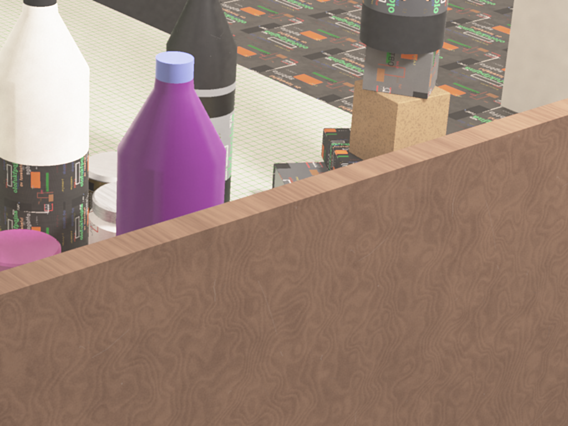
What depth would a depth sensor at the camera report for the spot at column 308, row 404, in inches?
34.9
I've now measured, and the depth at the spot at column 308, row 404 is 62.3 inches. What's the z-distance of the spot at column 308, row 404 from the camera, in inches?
62.3
